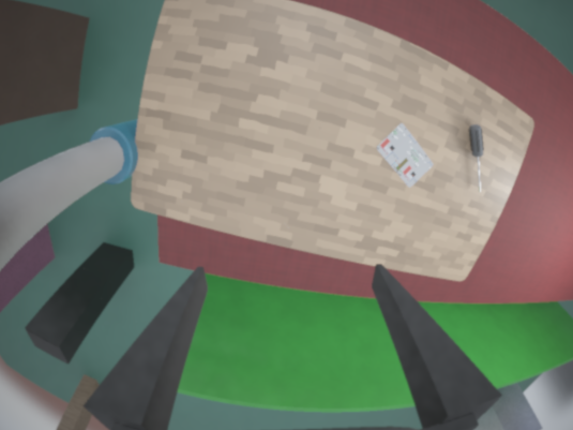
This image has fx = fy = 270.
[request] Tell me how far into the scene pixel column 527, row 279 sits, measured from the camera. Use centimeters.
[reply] around 48.4 cm
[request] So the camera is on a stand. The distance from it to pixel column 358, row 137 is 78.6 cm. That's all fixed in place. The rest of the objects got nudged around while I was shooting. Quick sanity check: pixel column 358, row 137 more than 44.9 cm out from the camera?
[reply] yes
